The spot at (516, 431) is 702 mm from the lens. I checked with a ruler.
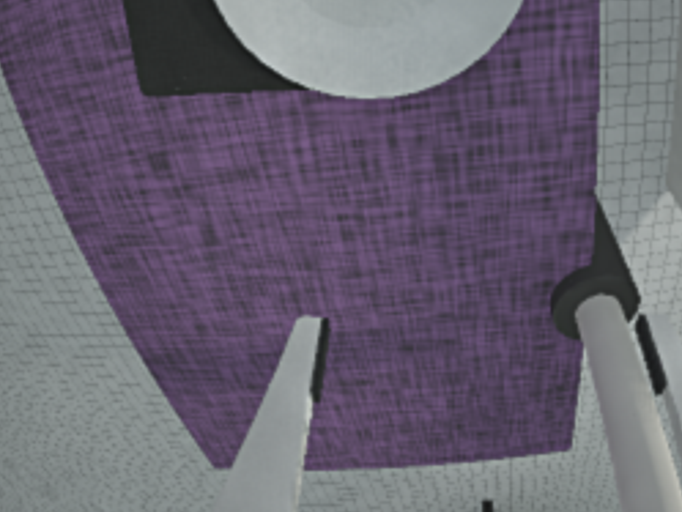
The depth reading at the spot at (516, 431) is 702 mm.
